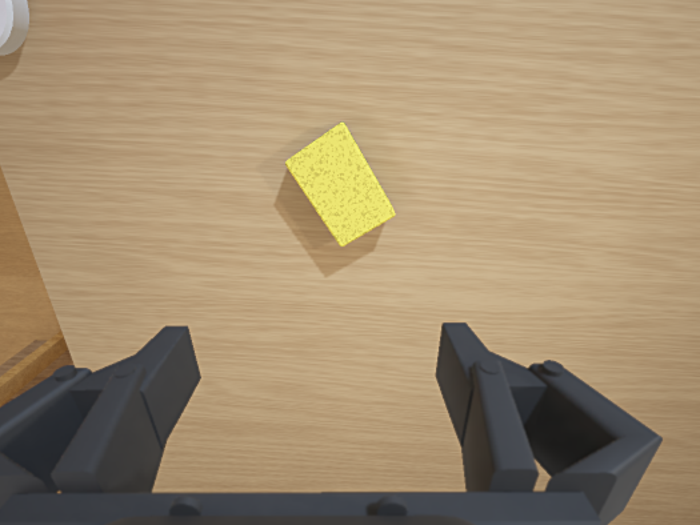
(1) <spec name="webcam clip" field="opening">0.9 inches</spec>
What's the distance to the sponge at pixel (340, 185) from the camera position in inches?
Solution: 13.7 inches
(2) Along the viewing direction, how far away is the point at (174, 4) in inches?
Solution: 12.8 inches
